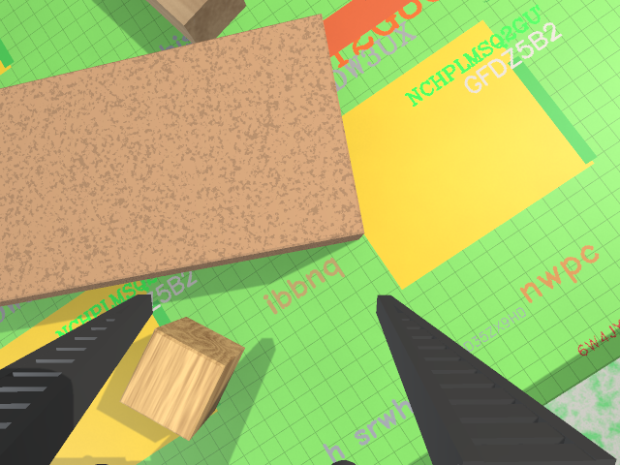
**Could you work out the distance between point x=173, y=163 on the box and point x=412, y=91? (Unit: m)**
0.121 metres

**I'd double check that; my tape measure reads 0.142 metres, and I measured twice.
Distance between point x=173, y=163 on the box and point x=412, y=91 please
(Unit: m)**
0.142 metres

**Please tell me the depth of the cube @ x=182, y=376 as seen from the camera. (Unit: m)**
0.184 metres

